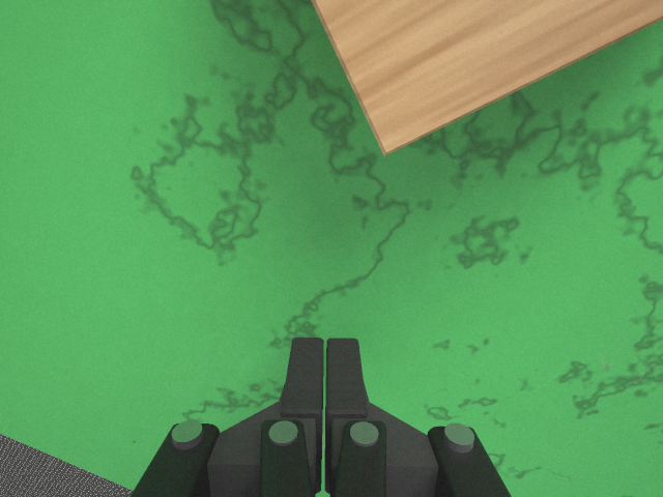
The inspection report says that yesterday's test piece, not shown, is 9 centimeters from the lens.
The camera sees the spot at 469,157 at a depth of 7.6 centimeters.
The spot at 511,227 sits 8.3 centimeters from the camera.
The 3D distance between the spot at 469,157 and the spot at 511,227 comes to 1.8 centimeters.
